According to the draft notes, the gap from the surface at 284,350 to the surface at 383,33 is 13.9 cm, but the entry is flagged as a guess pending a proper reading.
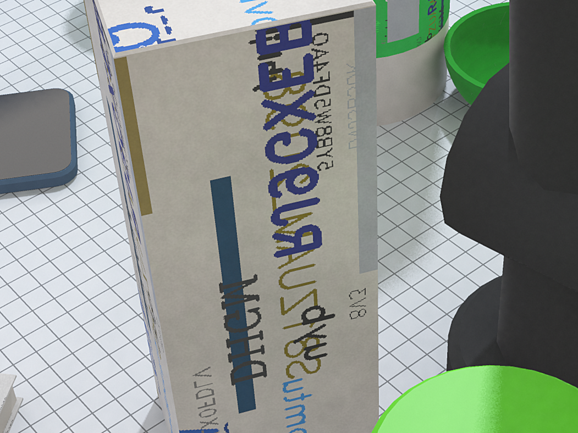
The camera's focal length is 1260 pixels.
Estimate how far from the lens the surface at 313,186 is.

About 35.4 cm from the camera.

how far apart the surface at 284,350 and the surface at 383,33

Around 22.7 cm, point to point.

